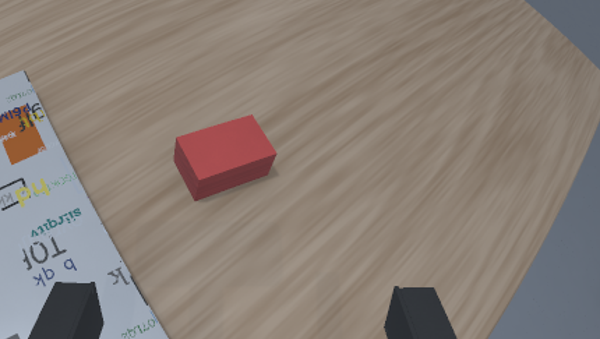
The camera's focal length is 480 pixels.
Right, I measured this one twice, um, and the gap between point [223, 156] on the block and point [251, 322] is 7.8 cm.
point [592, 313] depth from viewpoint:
100.1 cm
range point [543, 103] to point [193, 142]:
30.1 cm
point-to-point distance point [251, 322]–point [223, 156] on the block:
7.8 cm
